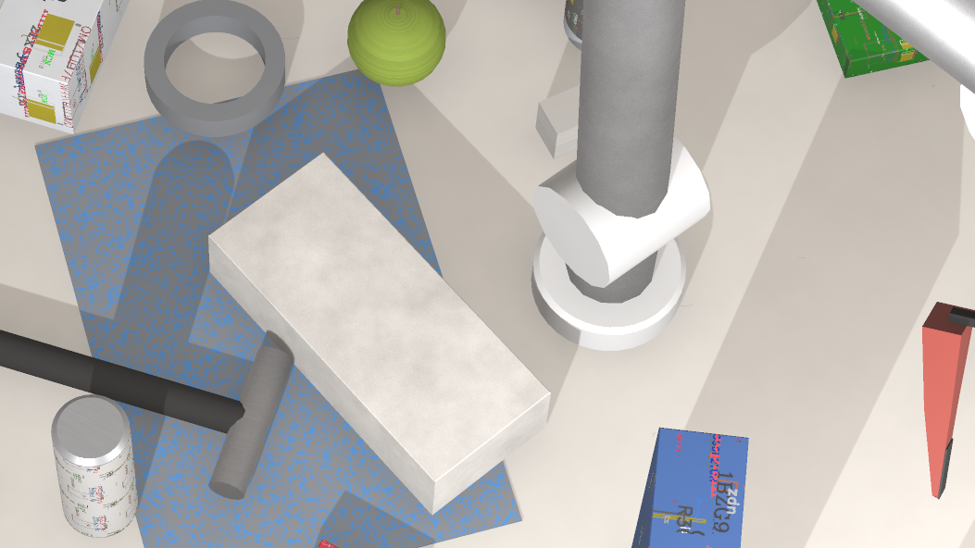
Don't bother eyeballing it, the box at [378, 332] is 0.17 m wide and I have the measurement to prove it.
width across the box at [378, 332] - 0.17 m
